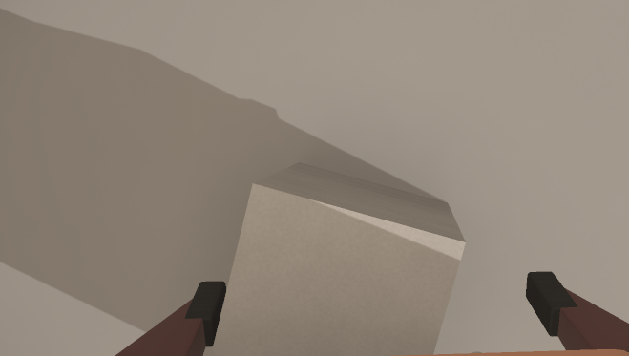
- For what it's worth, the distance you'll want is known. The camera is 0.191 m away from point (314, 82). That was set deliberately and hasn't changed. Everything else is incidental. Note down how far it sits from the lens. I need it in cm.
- 19.1 cm.
